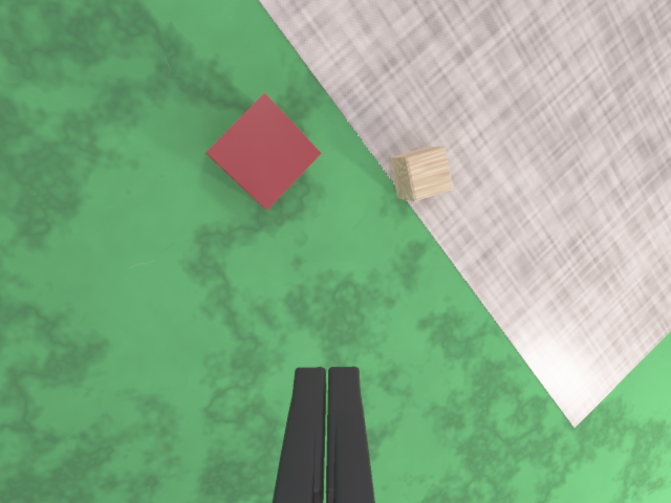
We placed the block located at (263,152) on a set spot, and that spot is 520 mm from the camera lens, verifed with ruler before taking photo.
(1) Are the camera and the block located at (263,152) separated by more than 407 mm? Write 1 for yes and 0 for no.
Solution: 1
